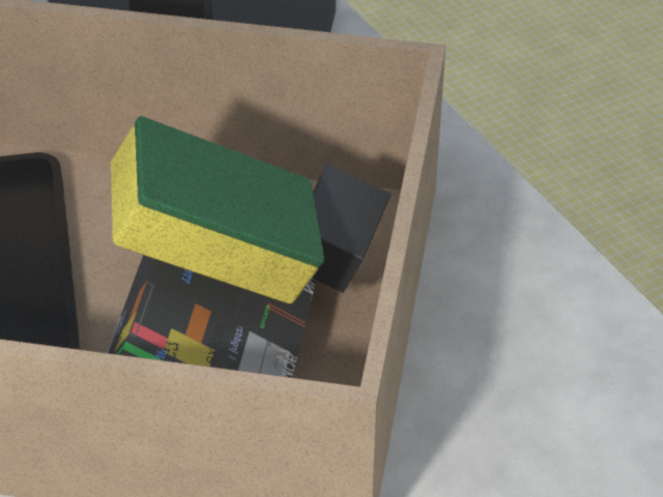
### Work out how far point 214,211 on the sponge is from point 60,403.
The distance is about 12.9 centimeters.

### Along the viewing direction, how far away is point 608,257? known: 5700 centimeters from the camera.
Roughly 237.9 centimeters. The 5700 centimeters figure must have the wrong number or unit.

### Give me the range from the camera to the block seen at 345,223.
The camera is 92.3 centimeters from the block seen at 345,223.

